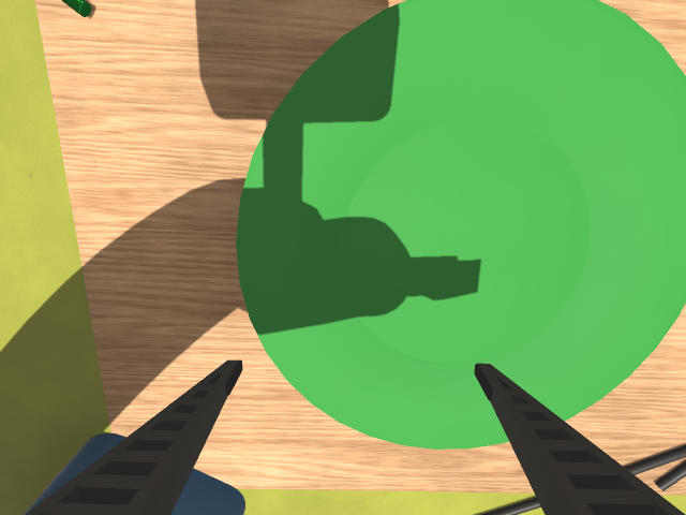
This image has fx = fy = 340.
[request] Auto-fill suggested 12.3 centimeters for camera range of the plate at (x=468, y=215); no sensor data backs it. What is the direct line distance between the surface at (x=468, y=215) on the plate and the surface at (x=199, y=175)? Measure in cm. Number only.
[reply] 13.3
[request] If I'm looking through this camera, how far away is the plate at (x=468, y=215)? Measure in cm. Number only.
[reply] 16.8
